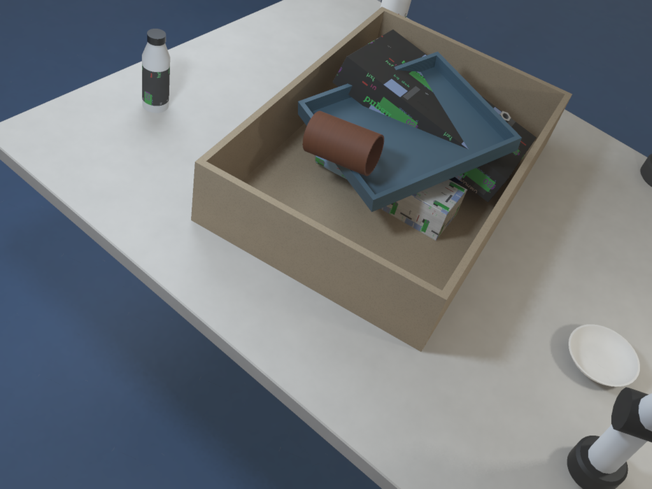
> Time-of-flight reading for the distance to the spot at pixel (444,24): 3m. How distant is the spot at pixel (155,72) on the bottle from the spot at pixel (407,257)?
0.52m.
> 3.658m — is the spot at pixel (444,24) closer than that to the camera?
Yes.
